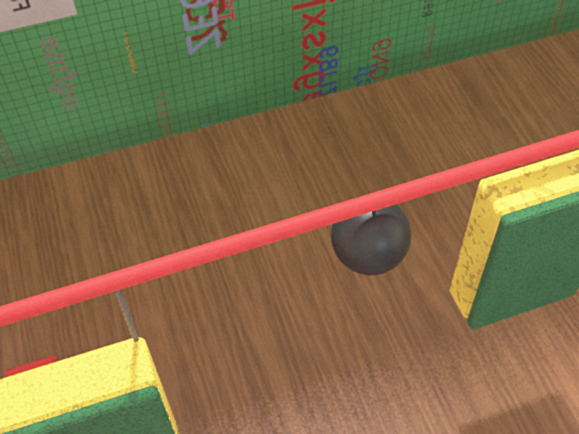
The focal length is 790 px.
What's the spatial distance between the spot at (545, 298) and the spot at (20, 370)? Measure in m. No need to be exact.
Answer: 0.31 meters.
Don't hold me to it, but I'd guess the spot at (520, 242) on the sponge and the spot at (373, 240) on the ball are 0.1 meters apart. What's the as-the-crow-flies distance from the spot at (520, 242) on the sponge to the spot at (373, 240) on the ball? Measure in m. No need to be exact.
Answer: 0.07 meters.
